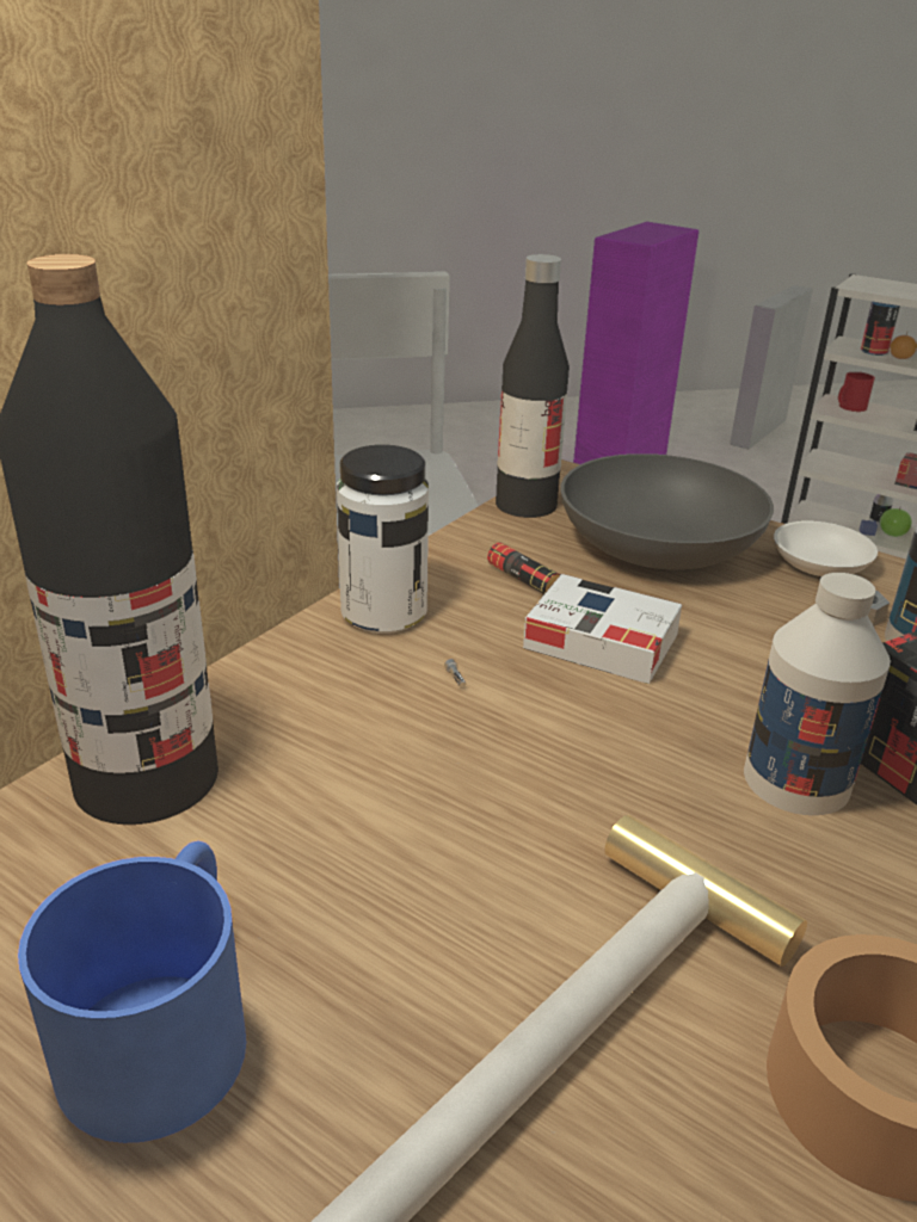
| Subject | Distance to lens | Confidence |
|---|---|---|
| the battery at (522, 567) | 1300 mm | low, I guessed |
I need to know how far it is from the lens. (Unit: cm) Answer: 85 cm
